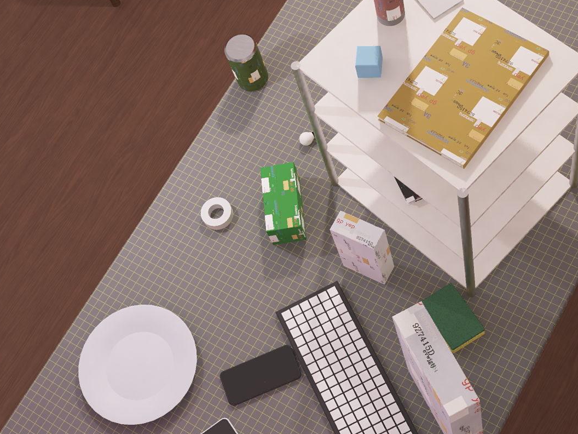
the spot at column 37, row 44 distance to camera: 3.41 m
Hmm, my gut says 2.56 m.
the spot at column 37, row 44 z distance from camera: 3.41 m
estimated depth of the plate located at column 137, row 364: 1.98 m
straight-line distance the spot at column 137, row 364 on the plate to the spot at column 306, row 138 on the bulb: 0.55 m
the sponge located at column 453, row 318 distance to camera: 1.88 m
